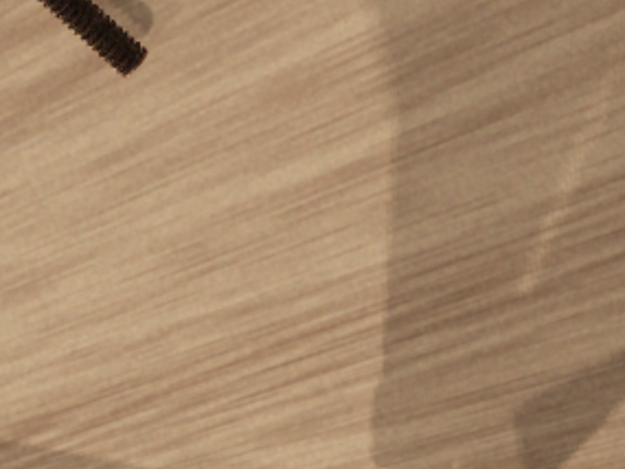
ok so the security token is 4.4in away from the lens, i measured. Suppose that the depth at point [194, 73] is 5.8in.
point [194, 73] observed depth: 5.8in.
